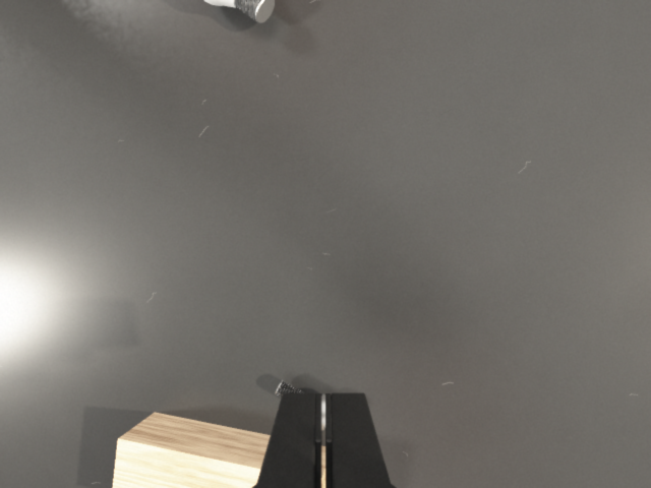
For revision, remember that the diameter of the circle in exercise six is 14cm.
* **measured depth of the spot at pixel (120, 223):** 24.4cm
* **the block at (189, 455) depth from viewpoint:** 20.6cm
